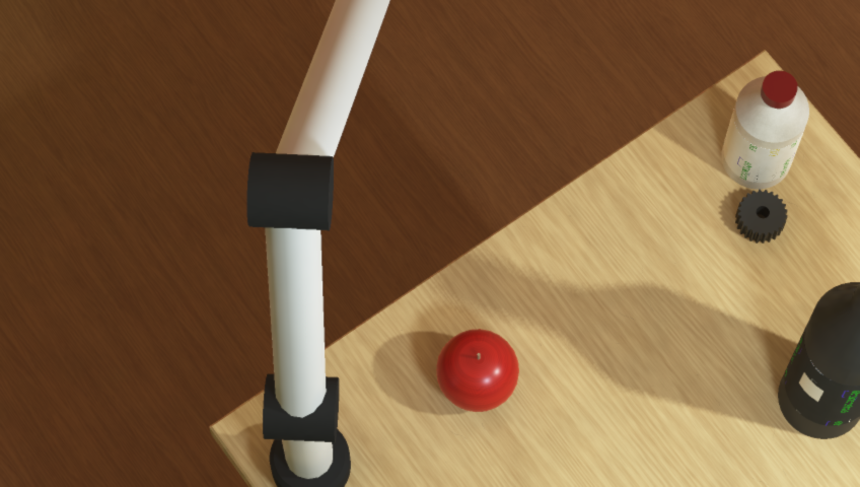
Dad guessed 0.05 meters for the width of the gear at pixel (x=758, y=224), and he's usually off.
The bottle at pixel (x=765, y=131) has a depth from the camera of 1.96 meters.
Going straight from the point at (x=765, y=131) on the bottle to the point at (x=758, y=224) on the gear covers 0.1 meters.
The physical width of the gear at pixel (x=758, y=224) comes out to 0.04 meters.
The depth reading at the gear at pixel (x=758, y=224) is 2.03 meters.
